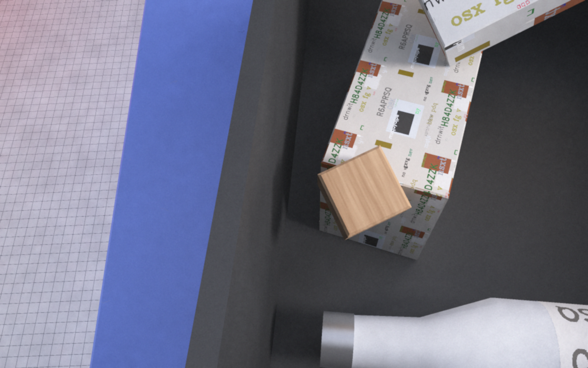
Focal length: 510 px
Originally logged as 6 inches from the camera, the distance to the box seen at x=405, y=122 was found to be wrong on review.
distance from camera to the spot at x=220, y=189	7 inches
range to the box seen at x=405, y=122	11 inches
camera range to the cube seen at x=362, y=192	9 inches
